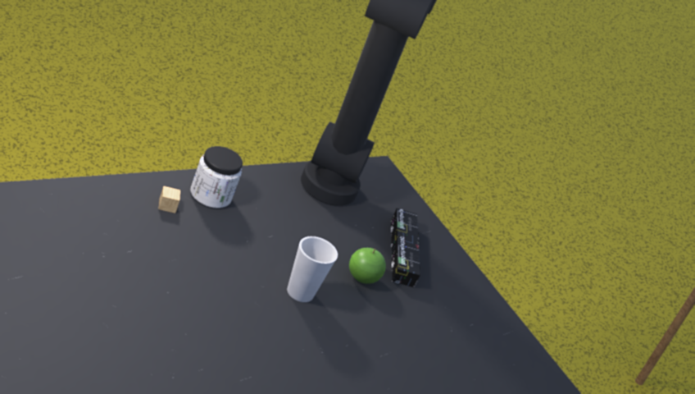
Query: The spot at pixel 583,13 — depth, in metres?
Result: ~6.49 m
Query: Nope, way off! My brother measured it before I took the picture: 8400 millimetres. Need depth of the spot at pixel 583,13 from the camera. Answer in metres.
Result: 8.4 m
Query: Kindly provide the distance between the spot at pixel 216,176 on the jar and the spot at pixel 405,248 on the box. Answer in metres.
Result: ~0.53 m
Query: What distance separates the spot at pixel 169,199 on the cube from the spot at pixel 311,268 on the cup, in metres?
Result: ~0.42 m
